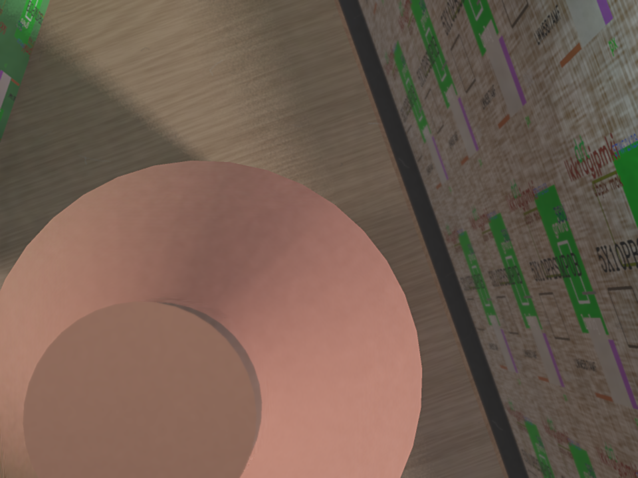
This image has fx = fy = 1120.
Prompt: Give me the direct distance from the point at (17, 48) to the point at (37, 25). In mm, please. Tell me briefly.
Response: Roughly 20 millimeters in a straight line.

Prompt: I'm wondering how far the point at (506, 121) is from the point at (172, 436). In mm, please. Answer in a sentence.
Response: I'd say 573 millimeters.

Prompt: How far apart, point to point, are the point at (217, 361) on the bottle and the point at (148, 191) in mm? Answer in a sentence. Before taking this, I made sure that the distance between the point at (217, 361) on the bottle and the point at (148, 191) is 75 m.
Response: It looks closer to 75 millimeters, so I'd double-check that 75 m.

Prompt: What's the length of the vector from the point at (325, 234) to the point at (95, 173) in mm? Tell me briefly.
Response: Somewhere around 265 millimeters.

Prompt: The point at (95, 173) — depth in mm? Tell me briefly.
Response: Approximately 458 millimeters.

